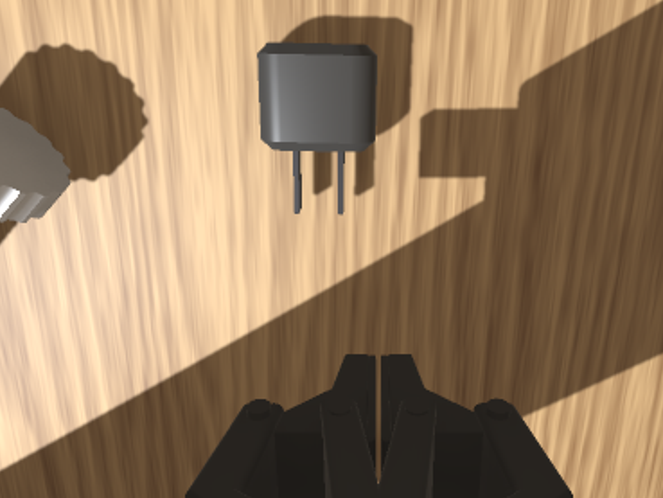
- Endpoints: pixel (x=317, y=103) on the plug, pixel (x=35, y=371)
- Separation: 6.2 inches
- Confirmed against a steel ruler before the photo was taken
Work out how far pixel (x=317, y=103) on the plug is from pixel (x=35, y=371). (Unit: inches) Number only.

6.2

